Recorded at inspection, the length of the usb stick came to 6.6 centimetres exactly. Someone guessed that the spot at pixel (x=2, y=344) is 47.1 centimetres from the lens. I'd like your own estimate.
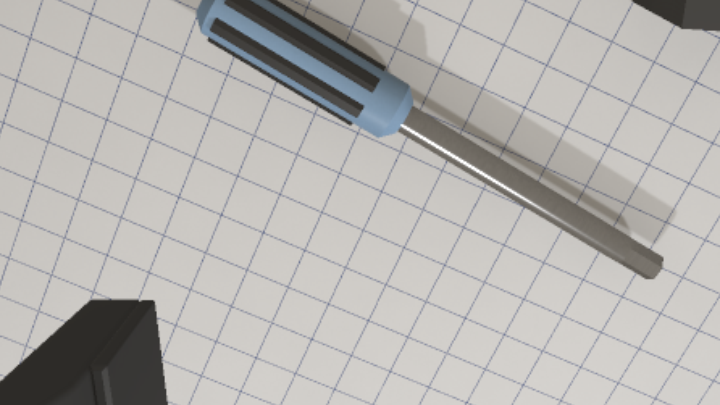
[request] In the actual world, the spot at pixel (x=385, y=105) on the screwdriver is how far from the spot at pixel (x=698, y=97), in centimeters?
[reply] About 7.9 centimetres.
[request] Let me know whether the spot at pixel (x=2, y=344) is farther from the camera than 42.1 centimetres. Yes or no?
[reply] No.
